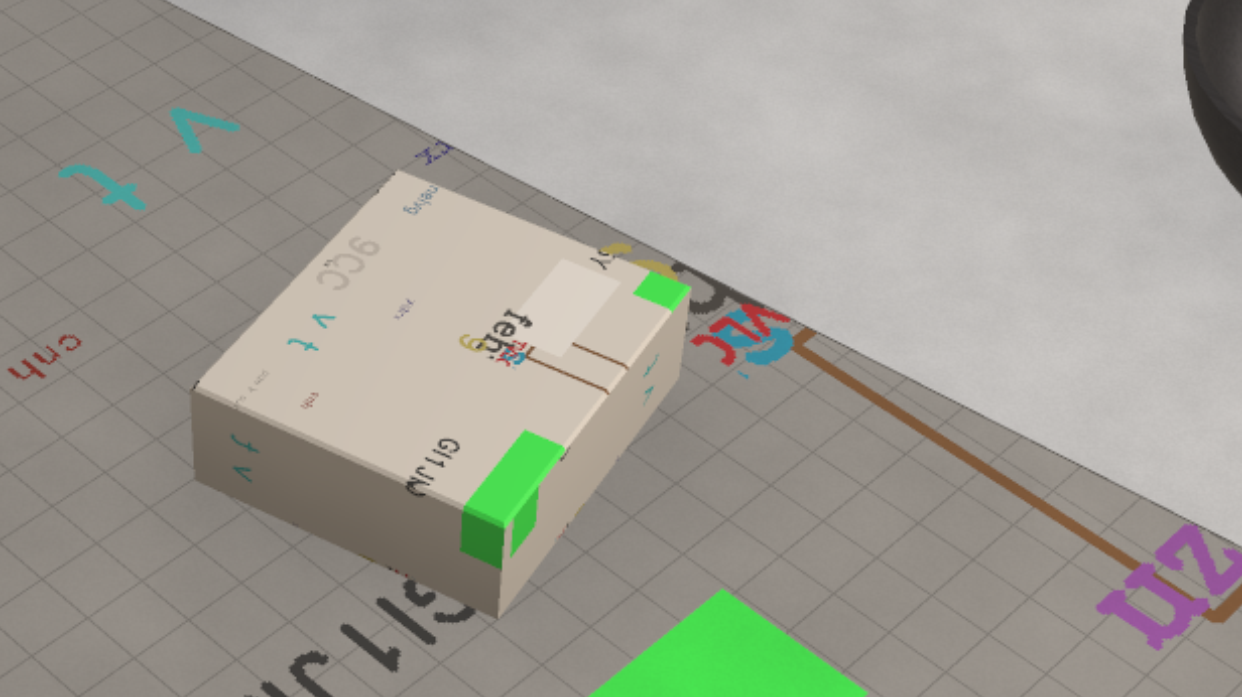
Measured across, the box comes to 7.9 centimeters.
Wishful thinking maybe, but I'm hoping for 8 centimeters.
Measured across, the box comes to 7.9 centimeters.
